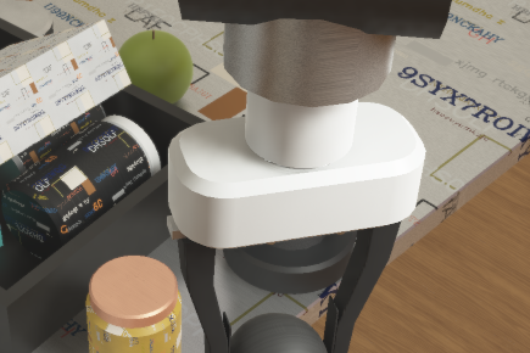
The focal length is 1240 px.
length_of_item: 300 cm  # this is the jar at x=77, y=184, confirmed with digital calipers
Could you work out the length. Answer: It looks closer to 15.7 cm, so I'd double-check that 300 cm.
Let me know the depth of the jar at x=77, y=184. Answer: Around 112 cm
